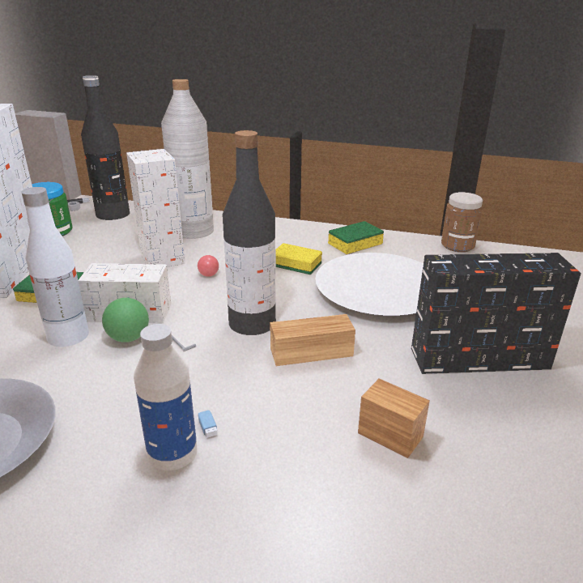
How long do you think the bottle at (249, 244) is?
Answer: 12 inches
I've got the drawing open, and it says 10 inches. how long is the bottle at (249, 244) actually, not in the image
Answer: 10 inches
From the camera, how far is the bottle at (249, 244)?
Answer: 25 inches
